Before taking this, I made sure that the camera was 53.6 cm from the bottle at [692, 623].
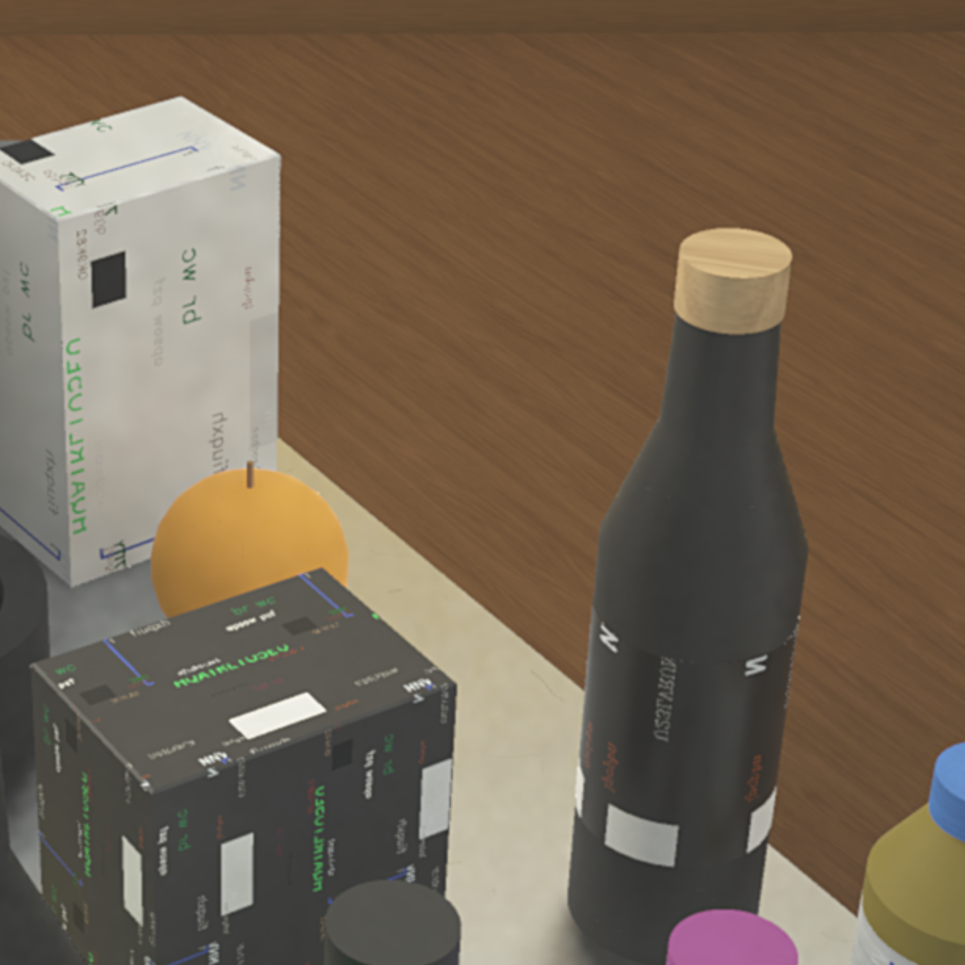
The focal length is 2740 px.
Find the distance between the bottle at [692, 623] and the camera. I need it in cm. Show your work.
Depth ≈ 53.6 cm, as given
There's nothing to calculate: the depth is 53.6 cm.
